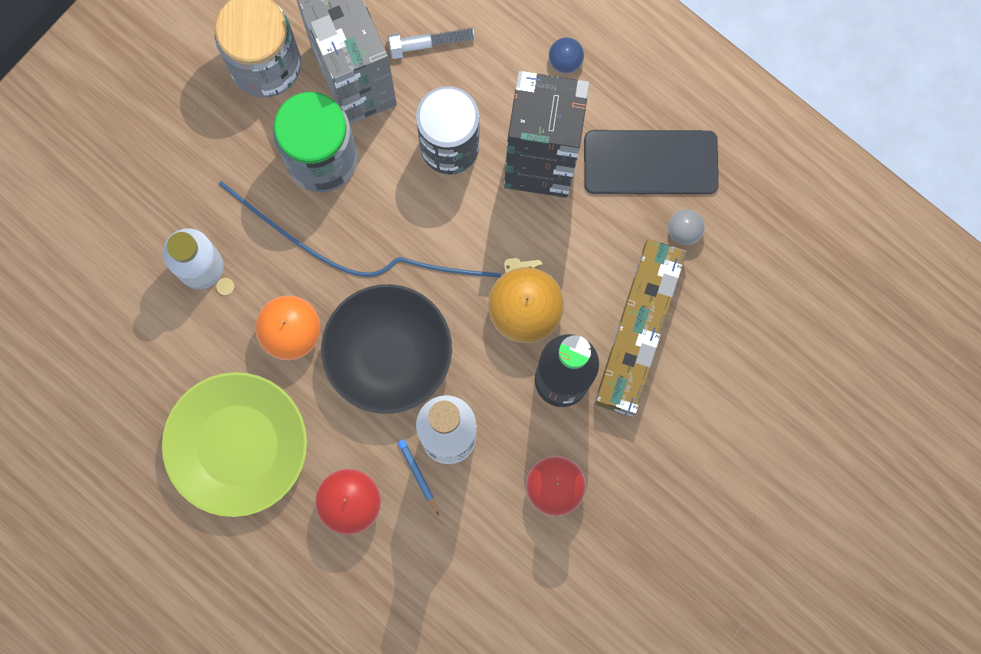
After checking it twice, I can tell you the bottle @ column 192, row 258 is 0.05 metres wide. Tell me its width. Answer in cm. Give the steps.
True size ≈ 5.0 cm (from the question)
No estimate is needed, so the answer is 5.0 cm.
